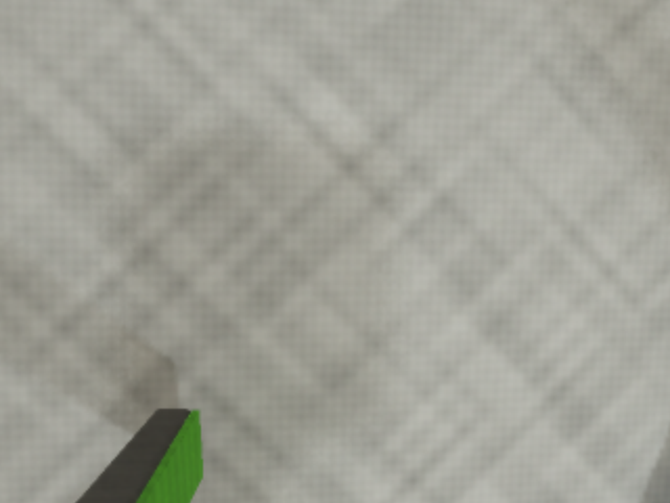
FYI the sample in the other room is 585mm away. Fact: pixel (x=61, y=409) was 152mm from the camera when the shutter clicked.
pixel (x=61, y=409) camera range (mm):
152
